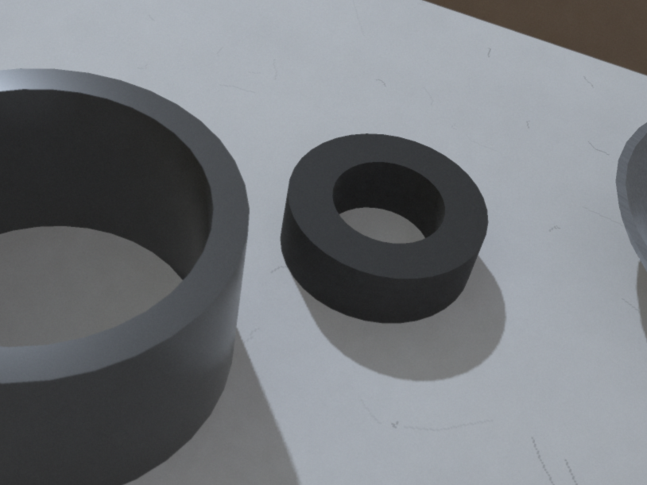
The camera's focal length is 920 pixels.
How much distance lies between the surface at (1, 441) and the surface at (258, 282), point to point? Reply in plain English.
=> It's about 9cm.
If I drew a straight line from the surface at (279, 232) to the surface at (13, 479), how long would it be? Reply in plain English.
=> Approximately 10.5cm.
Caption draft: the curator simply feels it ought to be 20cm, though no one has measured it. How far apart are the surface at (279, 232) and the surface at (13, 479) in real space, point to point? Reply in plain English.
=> The distance is about 10.5cm.
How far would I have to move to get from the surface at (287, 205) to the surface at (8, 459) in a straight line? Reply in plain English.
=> It comes to 10.1cm.
